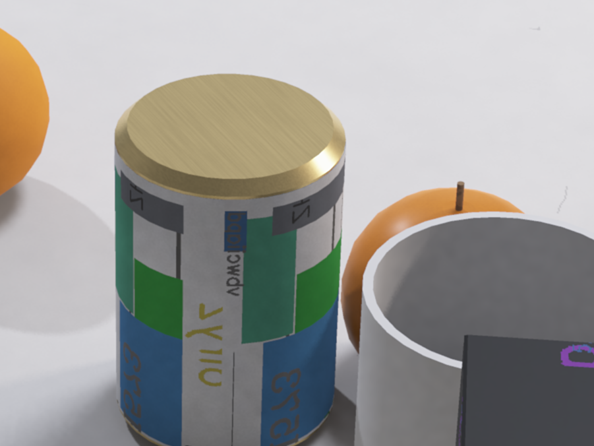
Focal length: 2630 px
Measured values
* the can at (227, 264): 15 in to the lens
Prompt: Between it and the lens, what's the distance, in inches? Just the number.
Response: 15

